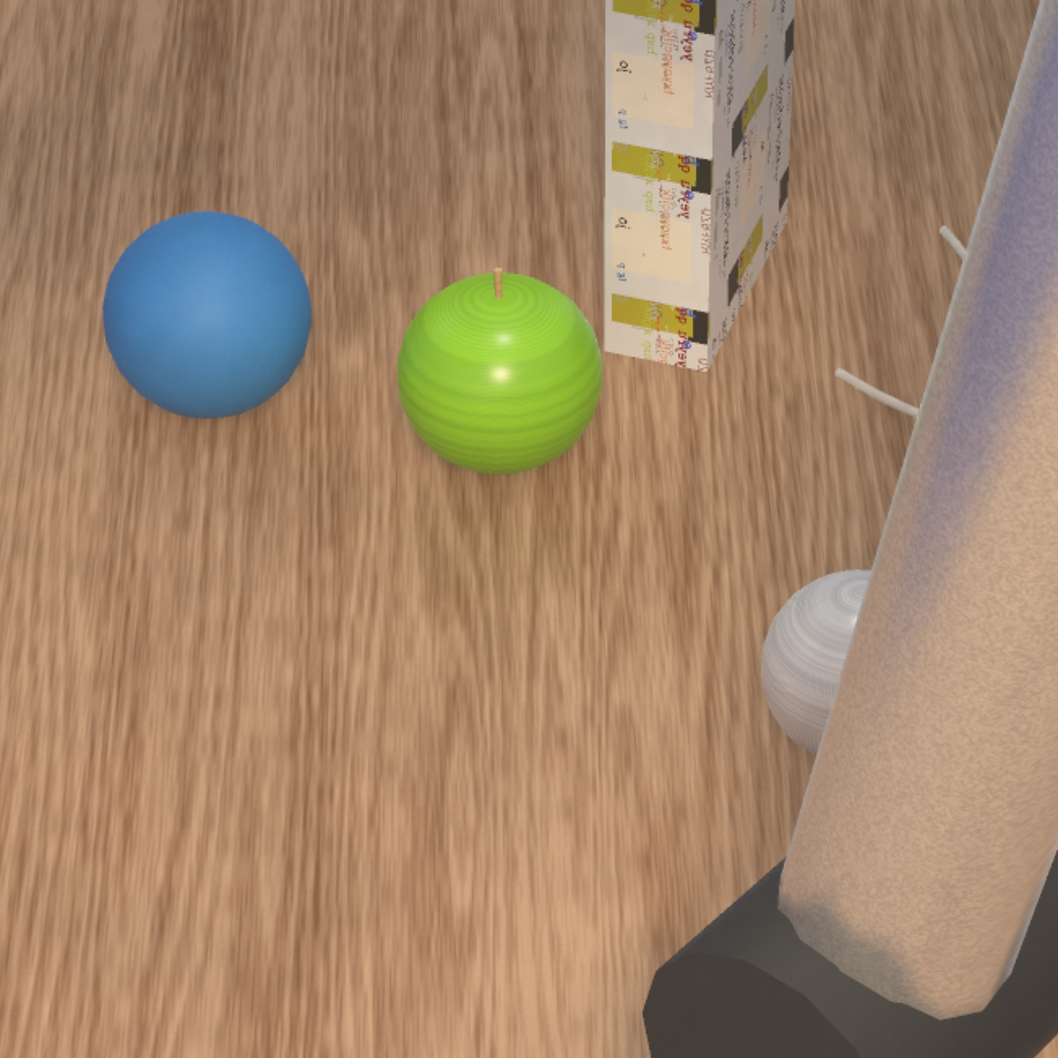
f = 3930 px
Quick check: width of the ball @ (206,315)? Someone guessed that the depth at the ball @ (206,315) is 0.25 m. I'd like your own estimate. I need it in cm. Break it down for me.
Depth ≈ 124.6 cm
Edge pixels: (104, 314), (310, 314)
Span in pixels = 310 - 104 = 206 px
Real span = depth × span in pixels / focal length = 124.6 × 206 / 3930 = 6.5 cm
